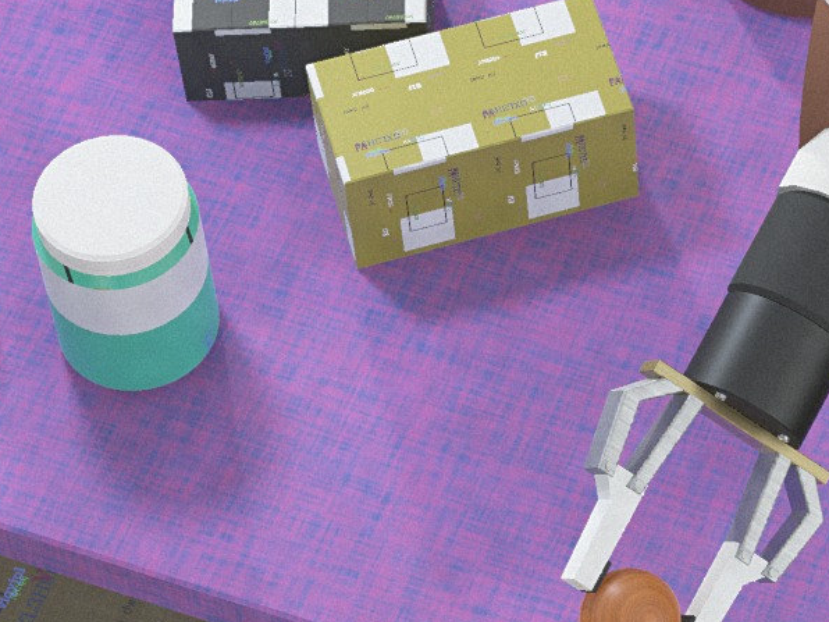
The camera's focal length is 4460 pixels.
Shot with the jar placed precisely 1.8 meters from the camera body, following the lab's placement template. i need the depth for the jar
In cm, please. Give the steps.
Distance from the camera = 180.0 cm, as given
Answer: 180.0 cm
